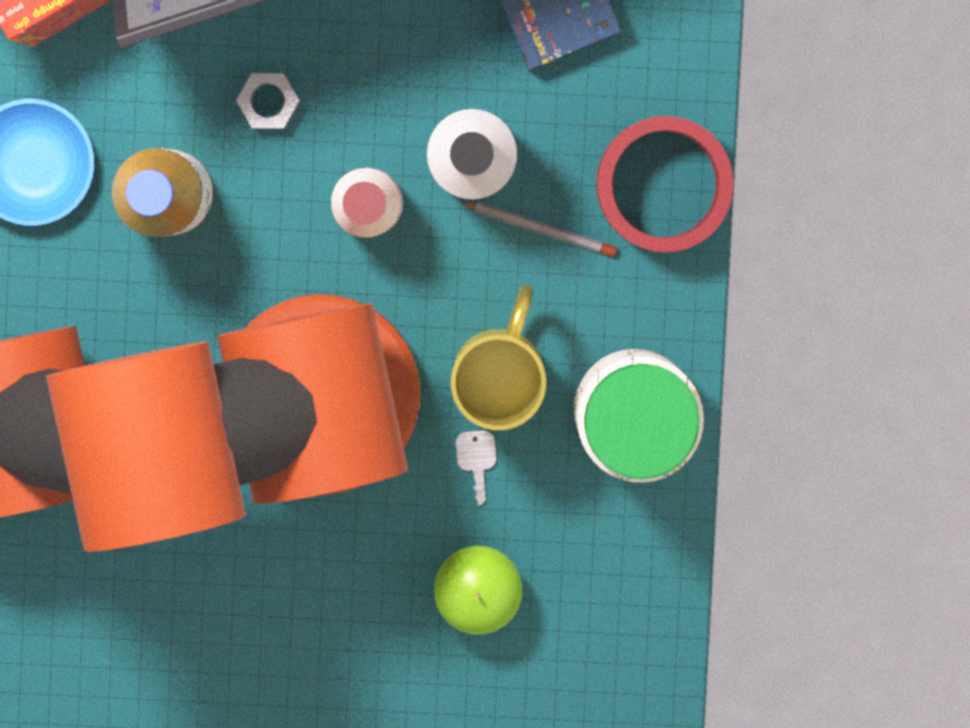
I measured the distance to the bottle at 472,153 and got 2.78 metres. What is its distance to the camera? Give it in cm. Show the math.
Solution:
Distance ≈ 278.0 cm (as stated)
So the depth is 278.0 cm.
